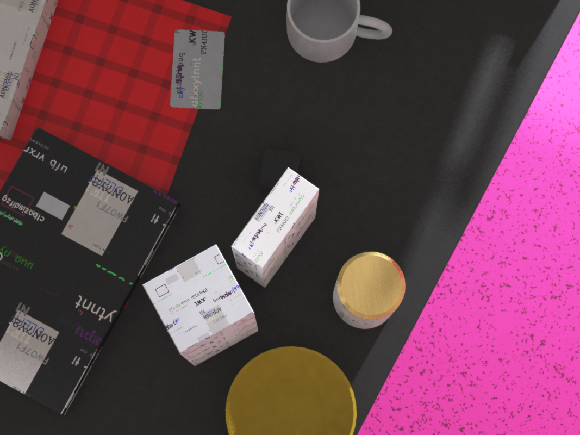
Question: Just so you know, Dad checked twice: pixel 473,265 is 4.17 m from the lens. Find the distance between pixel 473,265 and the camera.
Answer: 4.17 m

